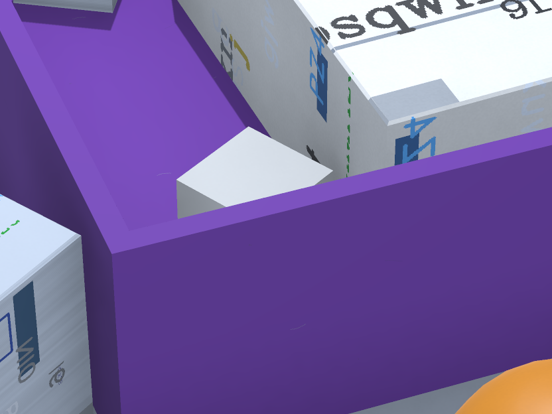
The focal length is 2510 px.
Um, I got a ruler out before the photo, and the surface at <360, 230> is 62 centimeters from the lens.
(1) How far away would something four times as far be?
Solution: 248 centimeters
